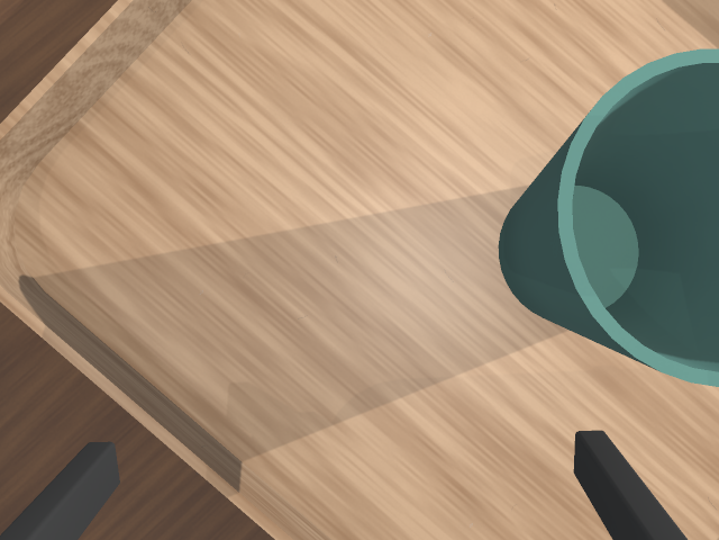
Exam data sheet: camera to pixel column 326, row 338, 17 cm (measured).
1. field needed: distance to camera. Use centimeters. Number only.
17
